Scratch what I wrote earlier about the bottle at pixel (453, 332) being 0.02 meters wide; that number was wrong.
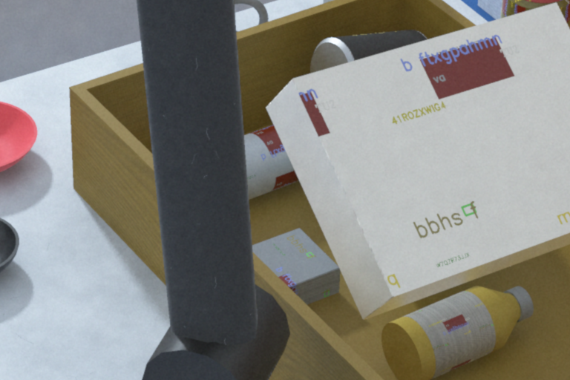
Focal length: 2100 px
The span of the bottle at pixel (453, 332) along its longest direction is 0.14 meters.
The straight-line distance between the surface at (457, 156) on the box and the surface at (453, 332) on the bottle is 0.15 meters.
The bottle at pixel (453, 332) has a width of 0.06 meters.
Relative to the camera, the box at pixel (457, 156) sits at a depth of 1.8 meters.
